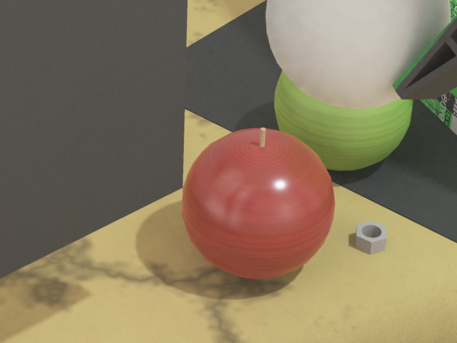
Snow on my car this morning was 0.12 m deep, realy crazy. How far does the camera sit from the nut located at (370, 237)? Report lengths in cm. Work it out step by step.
Real span ≈ 1.6 cm
Opposite edges: (355, 236), (386, 237)
Apparent span = √((386 − 355)² + (237 − 236)²) = 31 px
Focal length ≈ 1370 px
Depth = focal length × real span ÷ apparent span = 1370 × 1.6 ÷ 31 = 70.7 cm
